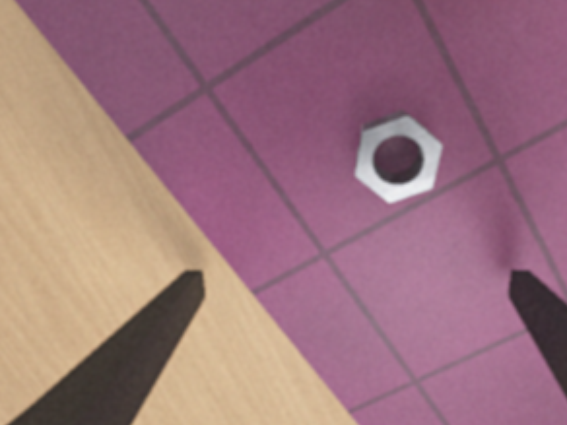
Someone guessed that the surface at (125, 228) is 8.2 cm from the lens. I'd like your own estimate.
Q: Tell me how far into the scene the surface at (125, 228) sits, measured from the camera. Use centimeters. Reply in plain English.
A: It's 12 cm away.
